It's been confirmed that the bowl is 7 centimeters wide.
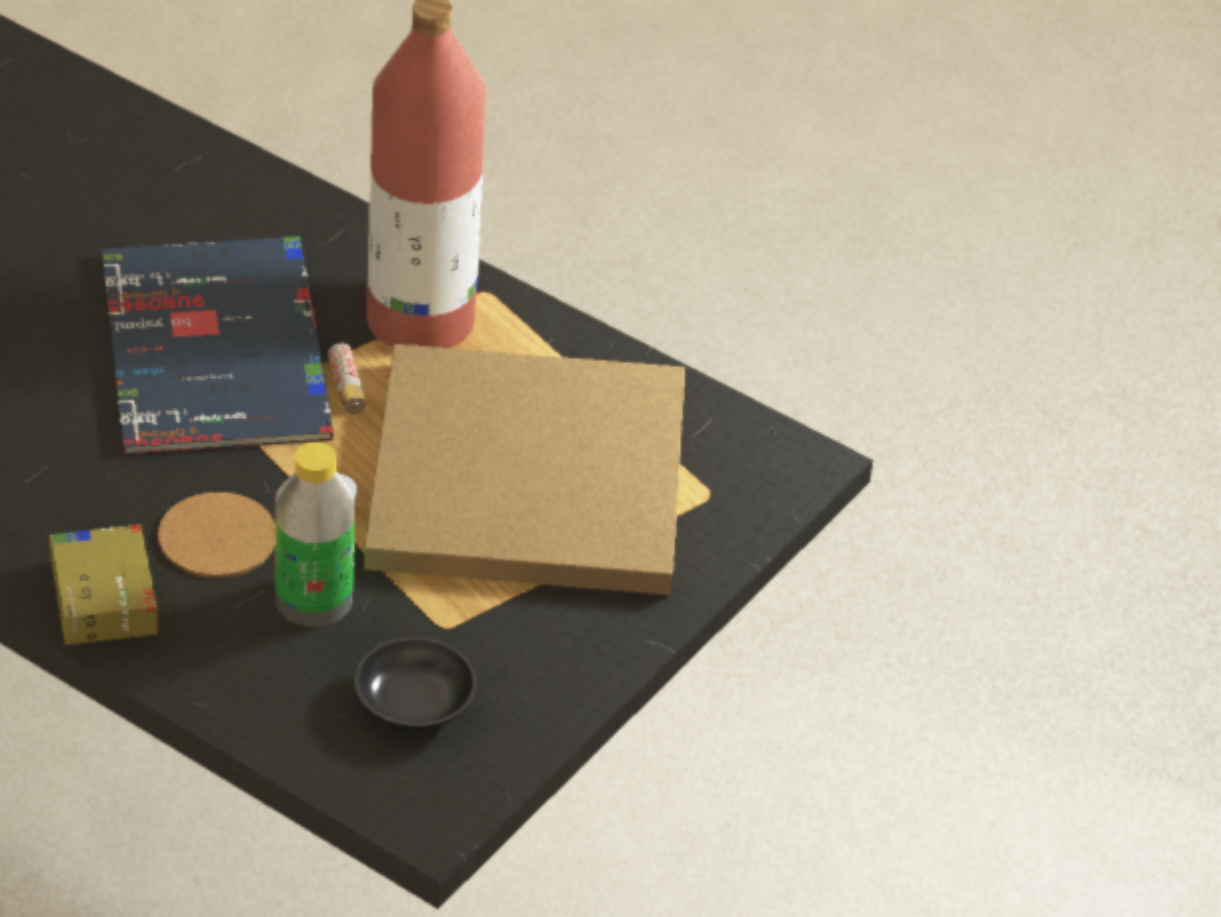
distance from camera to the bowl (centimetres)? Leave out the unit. 222
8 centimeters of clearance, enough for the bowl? yes
